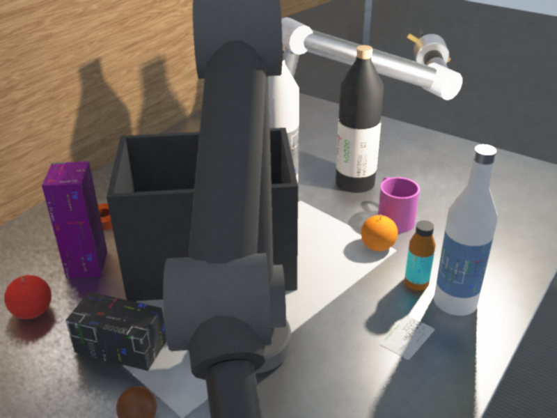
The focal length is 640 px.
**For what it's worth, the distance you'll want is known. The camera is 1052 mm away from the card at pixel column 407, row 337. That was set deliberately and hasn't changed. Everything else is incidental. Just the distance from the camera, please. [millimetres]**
1052 mm

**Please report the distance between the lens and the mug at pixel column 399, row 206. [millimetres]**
1247 mm

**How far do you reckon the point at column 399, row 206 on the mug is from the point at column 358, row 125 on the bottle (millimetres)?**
191 mm

